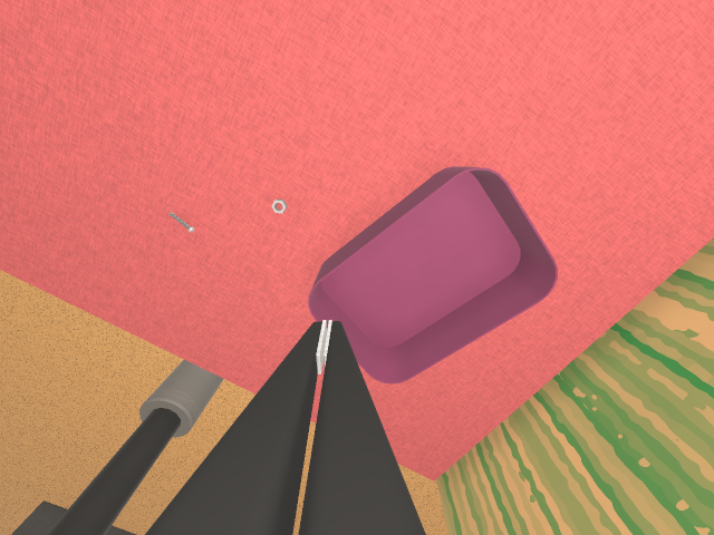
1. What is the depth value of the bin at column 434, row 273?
Around 38.6 cm.
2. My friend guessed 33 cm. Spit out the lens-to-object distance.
About 38.6 cm.
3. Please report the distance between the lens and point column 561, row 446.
40.2 cm from the camera.
